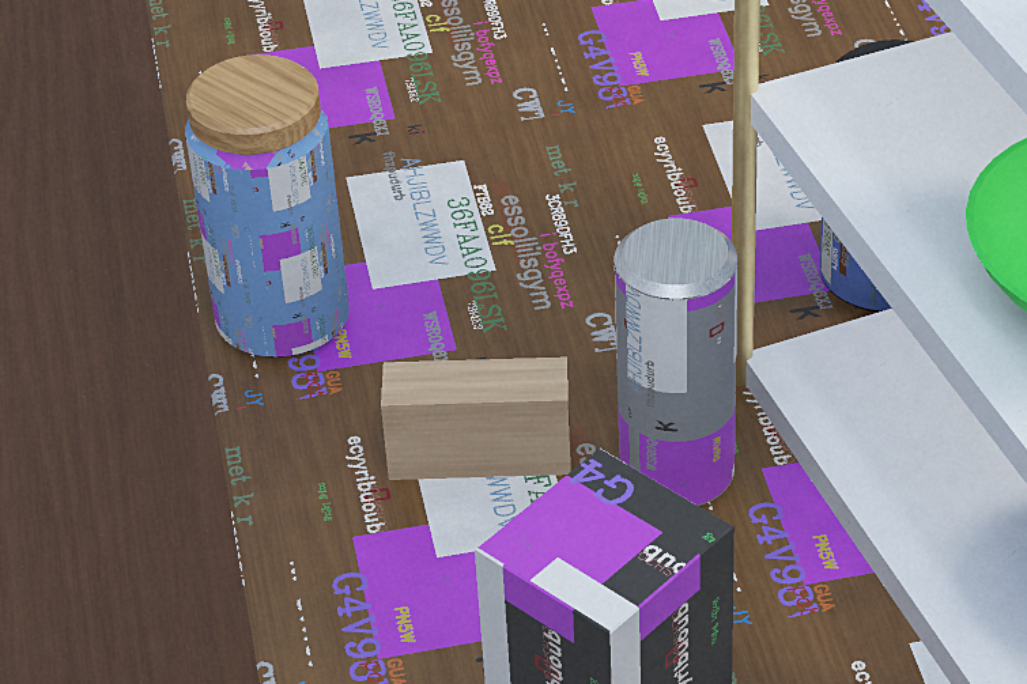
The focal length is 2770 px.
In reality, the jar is 6 cm wide.
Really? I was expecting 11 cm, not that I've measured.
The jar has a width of 6 cm.
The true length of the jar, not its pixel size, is 15 cm.
